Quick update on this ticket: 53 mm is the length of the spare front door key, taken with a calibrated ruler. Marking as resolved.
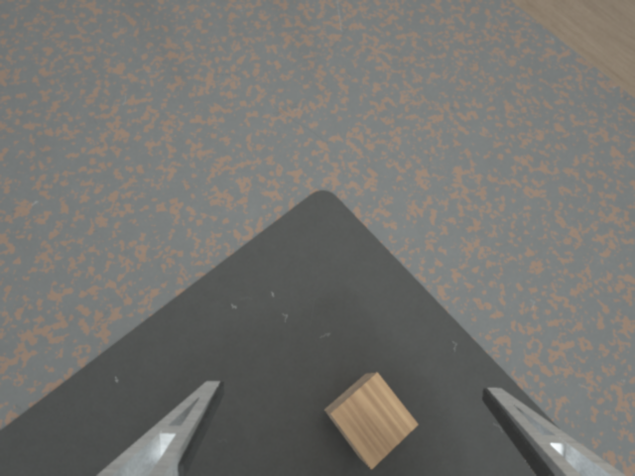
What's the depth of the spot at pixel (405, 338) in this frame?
239 mm, roughly.
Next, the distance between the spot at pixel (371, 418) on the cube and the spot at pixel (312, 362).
50 mm
